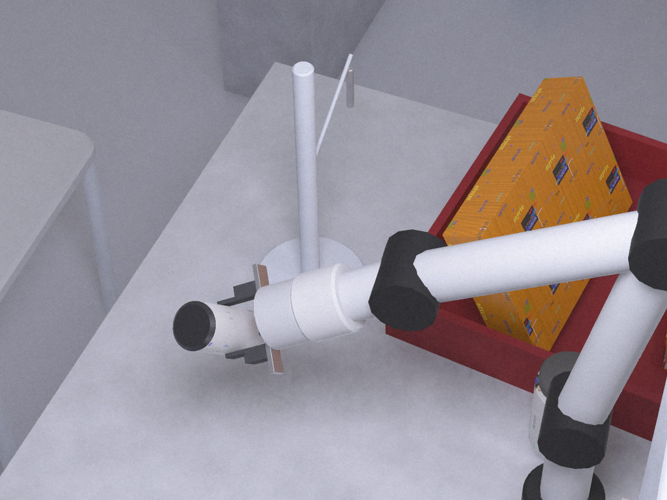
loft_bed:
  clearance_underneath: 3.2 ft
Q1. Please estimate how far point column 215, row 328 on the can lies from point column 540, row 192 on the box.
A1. 1.5 ft

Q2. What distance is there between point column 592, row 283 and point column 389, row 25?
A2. 5.1 ft

